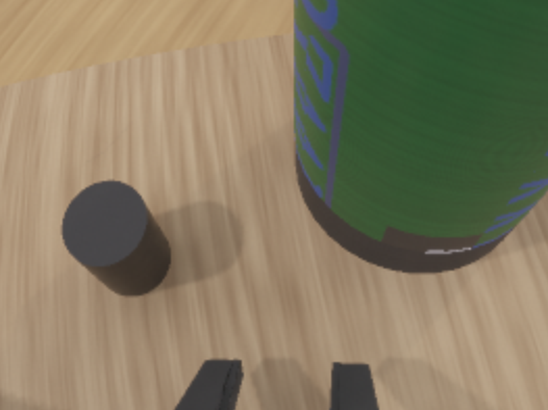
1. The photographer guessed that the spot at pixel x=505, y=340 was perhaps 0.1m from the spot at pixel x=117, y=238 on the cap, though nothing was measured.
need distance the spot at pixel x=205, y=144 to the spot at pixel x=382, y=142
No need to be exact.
Around 0.07m, point to point.
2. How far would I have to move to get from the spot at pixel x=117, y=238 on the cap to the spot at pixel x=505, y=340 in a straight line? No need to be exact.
About 0.09m apart.
